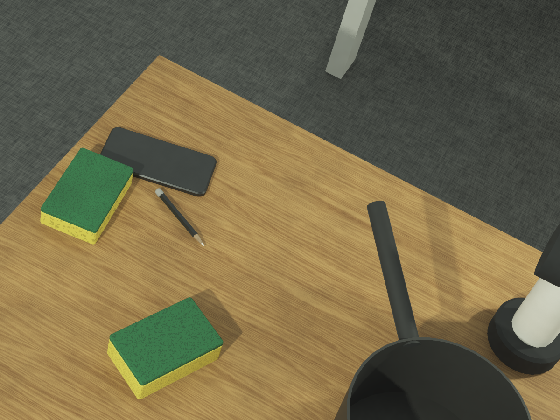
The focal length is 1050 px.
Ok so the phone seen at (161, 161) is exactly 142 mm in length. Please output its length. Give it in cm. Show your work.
Physical span = 14.2 cm, as given
Answer: 14.2 cm
